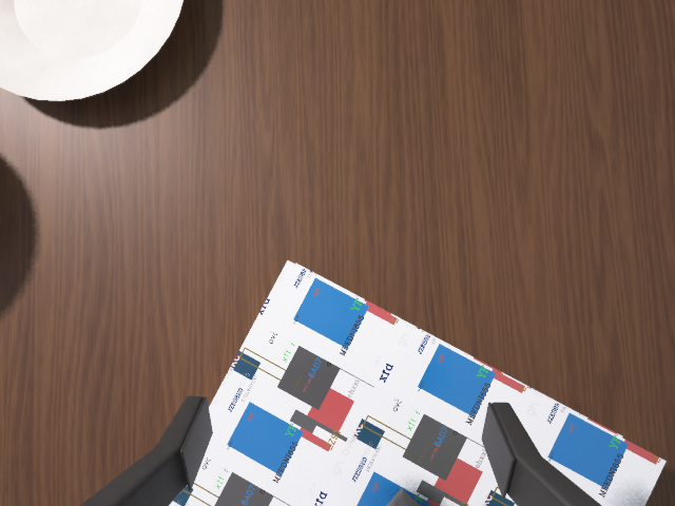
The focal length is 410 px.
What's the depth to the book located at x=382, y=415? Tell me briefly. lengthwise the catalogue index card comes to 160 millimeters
Relative to the camera, the book located at x=382, y=415 sits at a depth of 207 millimeters.
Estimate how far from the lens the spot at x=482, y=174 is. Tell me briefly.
Measured from the camera, the spot at x=482, y=174 is 248 millimeters away.
